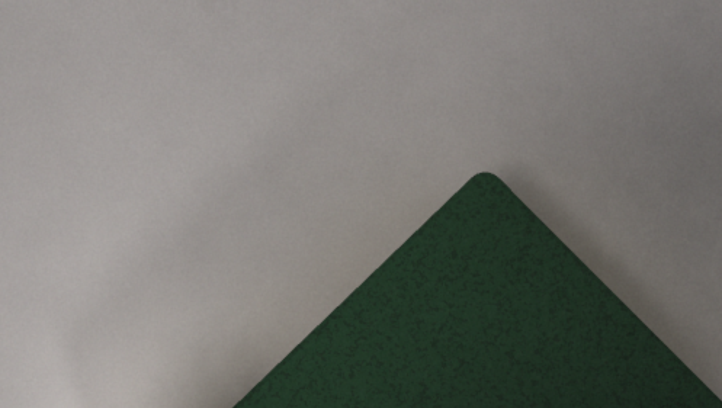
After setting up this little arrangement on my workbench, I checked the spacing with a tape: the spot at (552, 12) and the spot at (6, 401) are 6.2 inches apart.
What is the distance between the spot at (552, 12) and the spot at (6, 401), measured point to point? 6.2 inches
